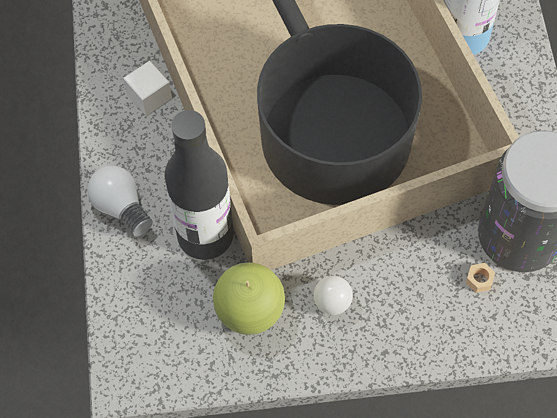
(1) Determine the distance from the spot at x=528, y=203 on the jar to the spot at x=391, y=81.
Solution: 25.9 centimetres.
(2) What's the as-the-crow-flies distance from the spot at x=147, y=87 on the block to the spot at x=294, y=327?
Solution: 31.1 centimetres.
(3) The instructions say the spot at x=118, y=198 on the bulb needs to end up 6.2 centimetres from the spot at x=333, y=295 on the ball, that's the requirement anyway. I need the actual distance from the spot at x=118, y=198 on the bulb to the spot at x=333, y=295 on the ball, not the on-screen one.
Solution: 24.5 centimetres.
